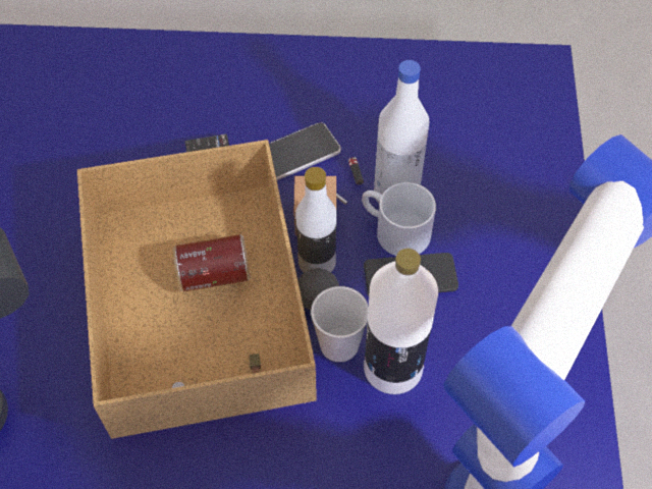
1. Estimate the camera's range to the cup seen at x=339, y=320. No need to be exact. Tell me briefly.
5 ft, roughly.
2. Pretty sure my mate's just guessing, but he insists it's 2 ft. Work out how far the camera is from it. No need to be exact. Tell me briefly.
Its depth is about 5 ft.
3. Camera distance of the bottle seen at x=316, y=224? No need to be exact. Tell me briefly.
4 ft, roughly.
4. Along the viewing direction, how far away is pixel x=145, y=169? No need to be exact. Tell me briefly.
Around 5 ft.
